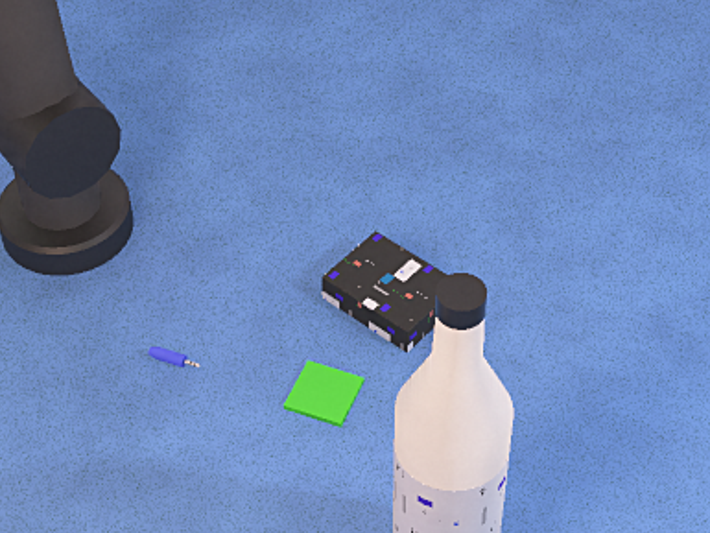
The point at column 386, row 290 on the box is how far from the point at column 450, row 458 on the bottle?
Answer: Approx. 32.2 cm.
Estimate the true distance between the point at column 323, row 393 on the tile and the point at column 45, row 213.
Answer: Approx. 28.5 cm.
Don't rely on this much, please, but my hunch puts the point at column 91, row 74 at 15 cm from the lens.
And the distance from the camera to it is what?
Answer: Approx. 148.7 cm.
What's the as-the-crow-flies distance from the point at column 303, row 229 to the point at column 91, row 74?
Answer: Approx. 29.6 cm.
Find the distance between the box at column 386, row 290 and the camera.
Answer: Approx. 126 cm.
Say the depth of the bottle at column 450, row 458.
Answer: Approx. 95.5 cm.
